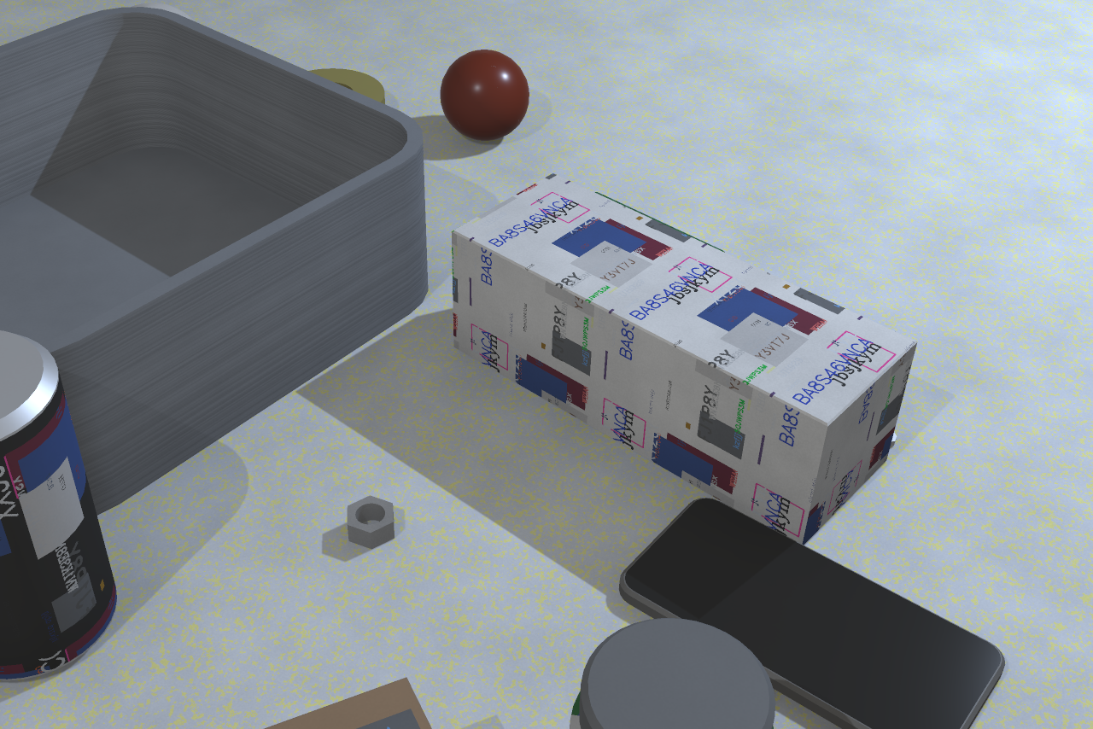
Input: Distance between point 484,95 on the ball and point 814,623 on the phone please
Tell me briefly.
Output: Roughly 40.3 centimetres in a straight line.
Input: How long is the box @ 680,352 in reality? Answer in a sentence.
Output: I'd say 22.1 centimetres.
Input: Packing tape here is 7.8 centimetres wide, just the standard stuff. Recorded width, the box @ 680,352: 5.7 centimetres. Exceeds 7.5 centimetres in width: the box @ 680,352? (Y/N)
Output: N
